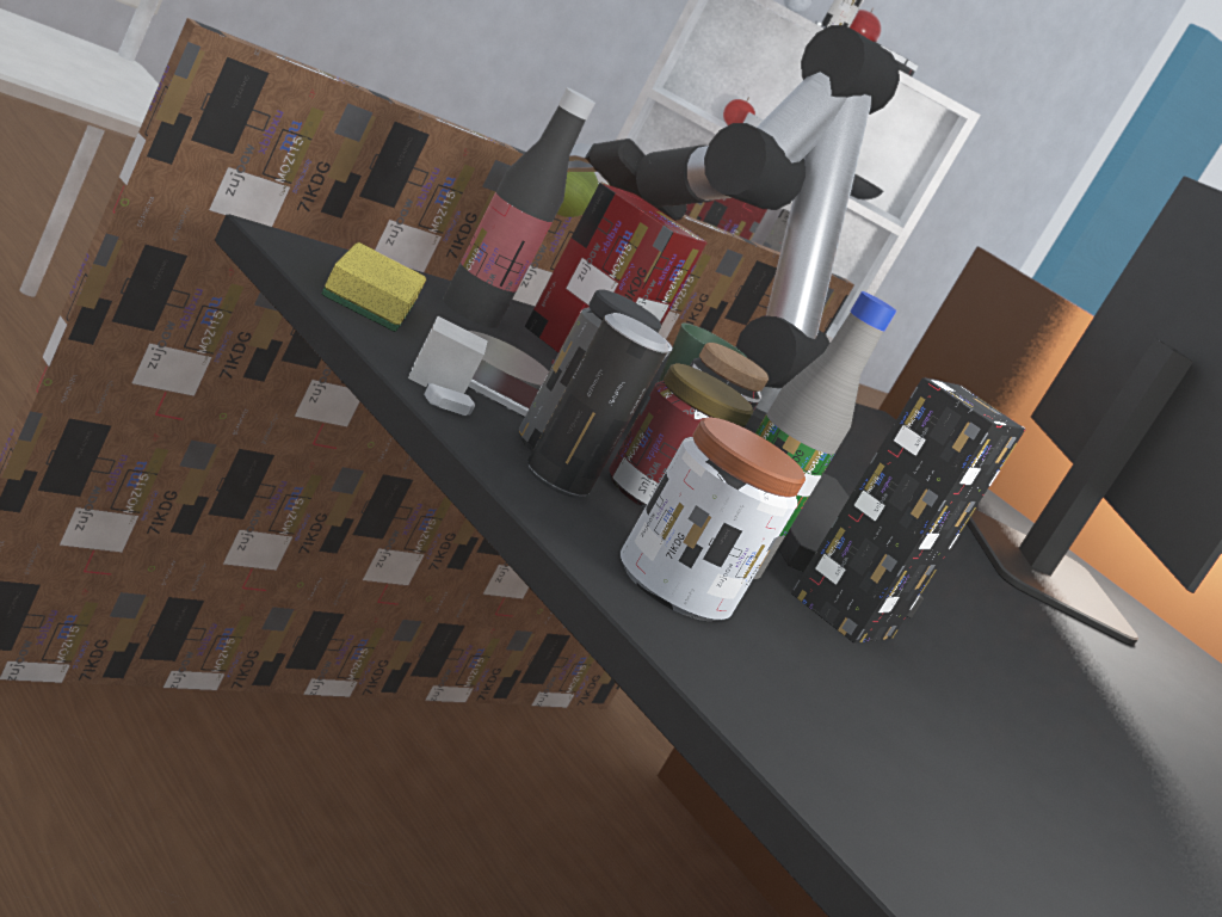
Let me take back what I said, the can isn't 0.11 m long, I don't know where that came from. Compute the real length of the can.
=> close to 0.14 m
